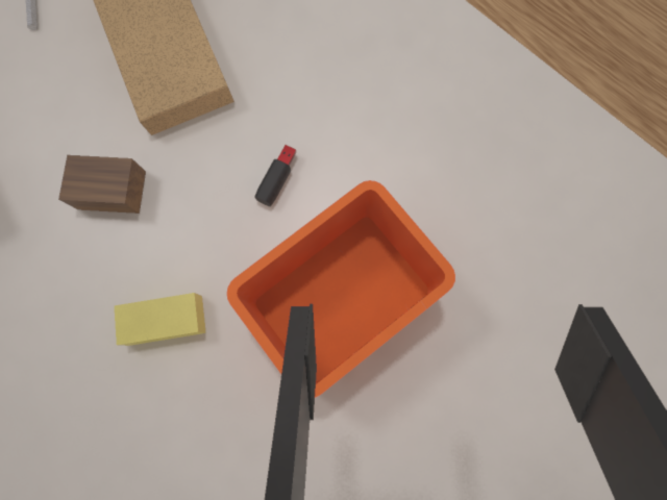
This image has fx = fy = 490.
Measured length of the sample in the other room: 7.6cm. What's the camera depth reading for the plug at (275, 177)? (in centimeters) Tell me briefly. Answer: 30.6cm or so.
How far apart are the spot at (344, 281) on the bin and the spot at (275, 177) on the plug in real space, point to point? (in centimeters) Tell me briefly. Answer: Looks like 7.8cm.
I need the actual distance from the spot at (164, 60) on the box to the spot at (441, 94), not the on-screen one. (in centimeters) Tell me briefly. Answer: approx 18.4cm
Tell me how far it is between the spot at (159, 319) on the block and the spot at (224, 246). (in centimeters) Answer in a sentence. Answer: They're about 5.9cm apart.
